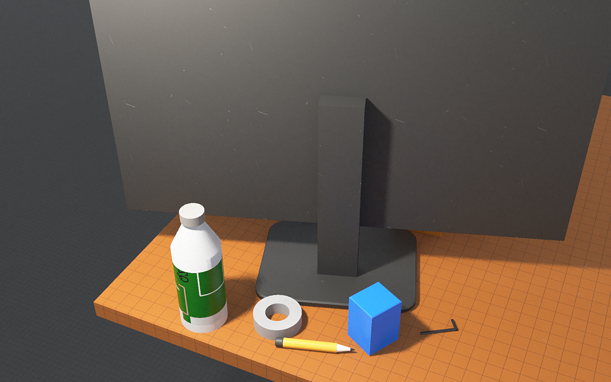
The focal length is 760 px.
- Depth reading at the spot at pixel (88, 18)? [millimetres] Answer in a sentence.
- The spot at pixel (88, 18) is at a depth of 3490 millimetres.
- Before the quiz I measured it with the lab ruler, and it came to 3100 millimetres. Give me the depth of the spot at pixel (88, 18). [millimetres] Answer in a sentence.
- The camera is separated from the spot at pixel (88, 18) by 3100 millimetres.
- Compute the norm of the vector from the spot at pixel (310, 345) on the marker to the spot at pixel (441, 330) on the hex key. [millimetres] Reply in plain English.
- Straight-line distance, the spot at pixel (310, 345) on the marker to the spot at pixel (441, 330) on the hex key: 153 millimetres.
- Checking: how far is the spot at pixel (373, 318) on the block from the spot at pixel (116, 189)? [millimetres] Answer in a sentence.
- The distance from the spot at pixel (373, 318) on the block to the spot at pixel (116, 189) is 1485 millimetres.
